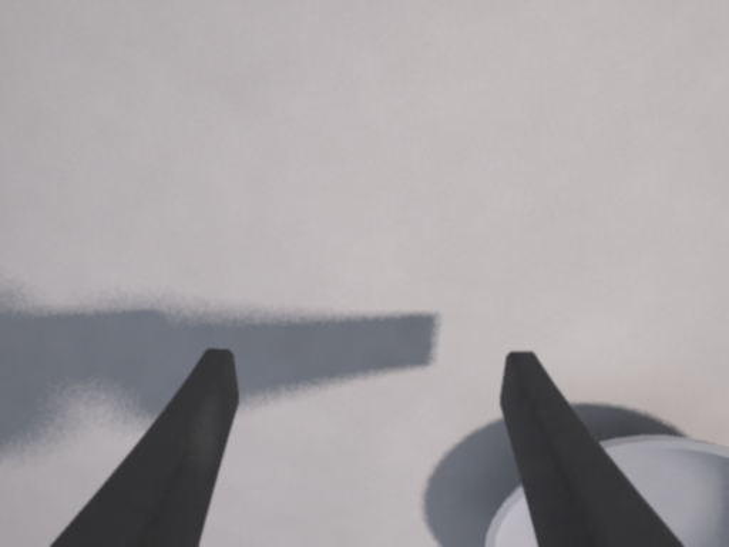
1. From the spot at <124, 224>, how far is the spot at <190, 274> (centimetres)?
2
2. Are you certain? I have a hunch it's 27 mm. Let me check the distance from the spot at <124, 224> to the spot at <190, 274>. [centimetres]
2
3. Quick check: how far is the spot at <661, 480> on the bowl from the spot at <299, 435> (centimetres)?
11.2
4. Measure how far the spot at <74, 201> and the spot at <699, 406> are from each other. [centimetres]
17.8
